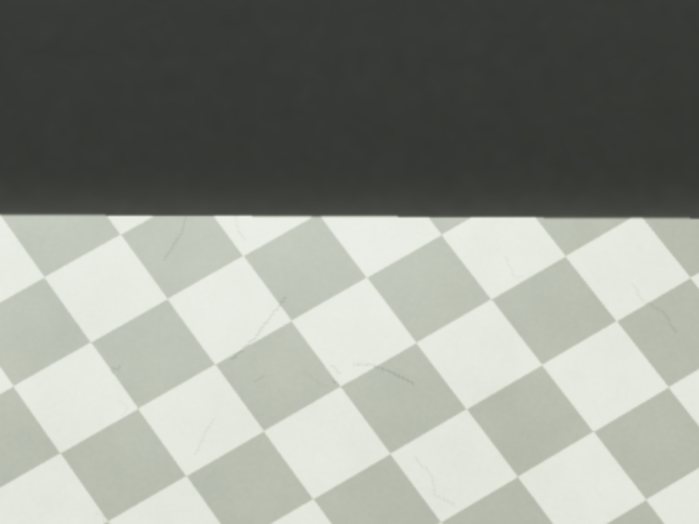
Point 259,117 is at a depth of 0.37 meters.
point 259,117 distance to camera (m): 0.37
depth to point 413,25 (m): 0.36
